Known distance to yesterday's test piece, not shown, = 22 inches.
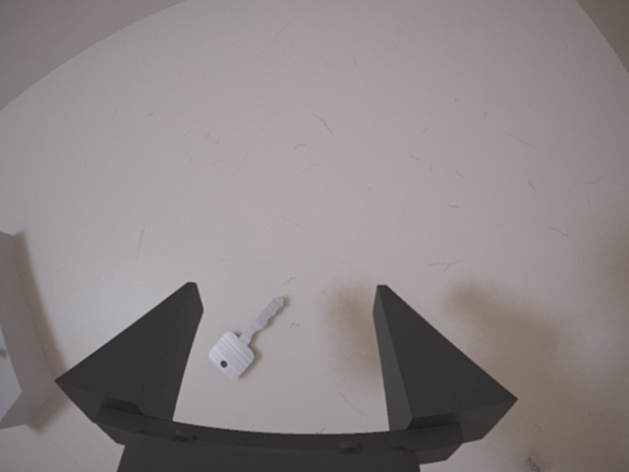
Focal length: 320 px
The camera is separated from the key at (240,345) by 5.8 inches.
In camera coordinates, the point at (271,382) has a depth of 5.7 inches.
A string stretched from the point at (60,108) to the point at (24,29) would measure 4.5 inches.
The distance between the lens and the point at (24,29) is 7 inches.
